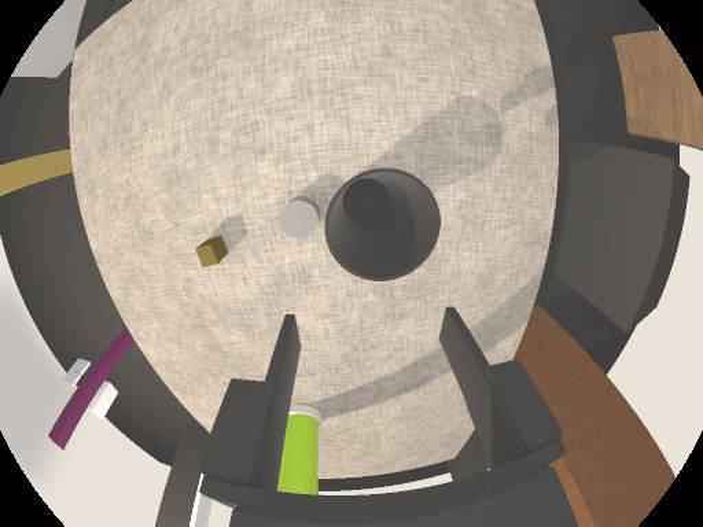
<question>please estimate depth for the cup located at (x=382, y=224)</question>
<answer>Estimated at 26.9 cm.</answer>
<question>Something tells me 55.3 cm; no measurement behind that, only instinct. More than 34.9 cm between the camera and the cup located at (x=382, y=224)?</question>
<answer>no</answer>
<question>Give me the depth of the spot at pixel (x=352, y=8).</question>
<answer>I'd estimate 16.8 cm.</answer>
